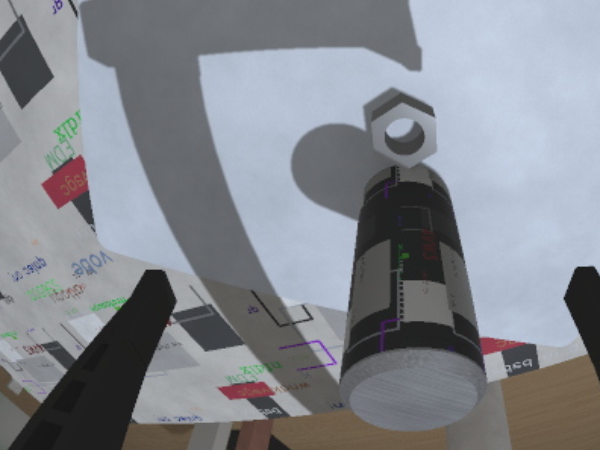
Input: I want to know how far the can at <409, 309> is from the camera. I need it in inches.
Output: 5 inches
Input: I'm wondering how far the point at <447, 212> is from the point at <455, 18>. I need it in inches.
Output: 4 inches
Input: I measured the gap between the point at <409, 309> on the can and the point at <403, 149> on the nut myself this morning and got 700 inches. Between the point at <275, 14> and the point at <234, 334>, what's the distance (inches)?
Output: 10 inches
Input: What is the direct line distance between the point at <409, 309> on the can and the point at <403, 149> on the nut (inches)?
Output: 700 inches can't be right. It looks like about 4 inches.
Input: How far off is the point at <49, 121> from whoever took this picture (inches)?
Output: 10 inches
